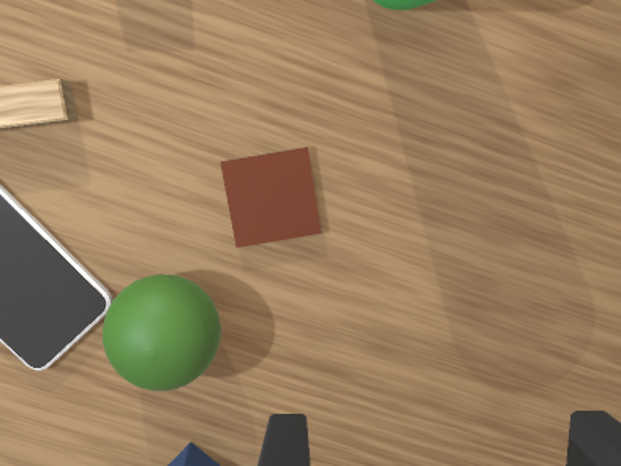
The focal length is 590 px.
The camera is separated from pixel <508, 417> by 39.5 cm.
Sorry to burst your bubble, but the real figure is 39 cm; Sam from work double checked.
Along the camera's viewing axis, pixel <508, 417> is 39 cm out.
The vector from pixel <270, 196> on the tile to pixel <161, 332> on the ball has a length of 10.2 cm.
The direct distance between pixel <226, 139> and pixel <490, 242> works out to 17.4 cm.
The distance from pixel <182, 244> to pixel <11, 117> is 11.8 cm.
